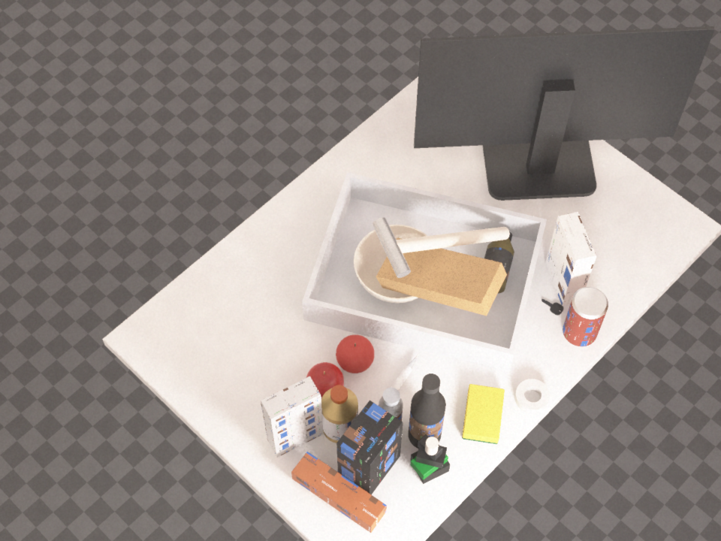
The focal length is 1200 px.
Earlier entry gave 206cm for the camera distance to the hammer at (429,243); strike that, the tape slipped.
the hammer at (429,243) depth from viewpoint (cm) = 218
